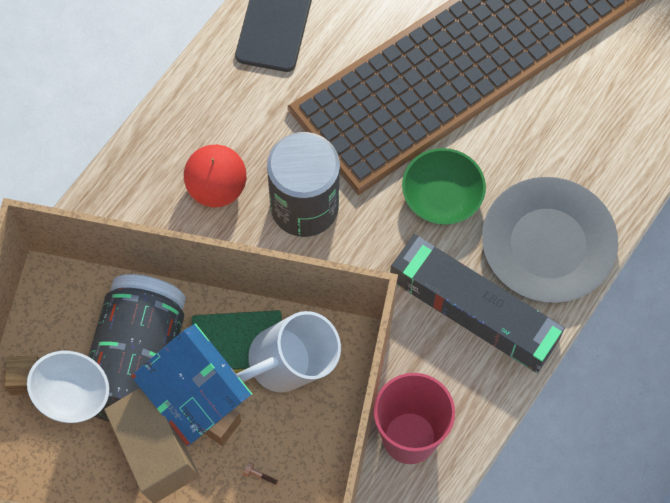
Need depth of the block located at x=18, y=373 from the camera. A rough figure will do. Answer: 1.6 metres
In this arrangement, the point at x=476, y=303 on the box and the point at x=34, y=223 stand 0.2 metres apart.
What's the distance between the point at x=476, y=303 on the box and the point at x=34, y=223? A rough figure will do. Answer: 0.2 metres
